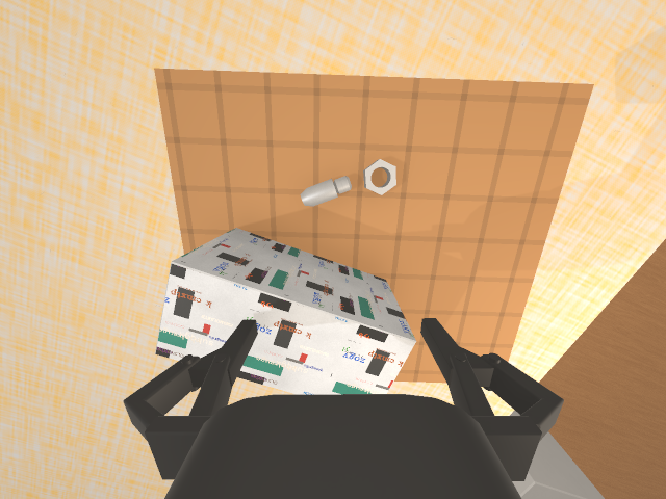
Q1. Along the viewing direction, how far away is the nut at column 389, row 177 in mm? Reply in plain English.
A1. I'd estimate 204 mm.

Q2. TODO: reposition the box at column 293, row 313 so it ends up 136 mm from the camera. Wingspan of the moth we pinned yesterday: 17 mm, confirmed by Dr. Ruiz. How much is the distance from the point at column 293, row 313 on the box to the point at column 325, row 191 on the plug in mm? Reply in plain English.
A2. I get 106 mm.

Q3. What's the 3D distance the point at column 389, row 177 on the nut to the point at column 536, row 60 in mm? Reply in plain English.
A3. Looks like 143 mm.

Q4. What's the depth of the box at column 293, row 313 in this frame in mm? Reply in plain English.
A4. The camera is 145 mm from the box at column 293, row 313.

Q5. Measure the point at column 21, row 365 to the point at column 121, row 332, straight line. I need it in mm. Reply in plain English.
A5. roughly 139 mm

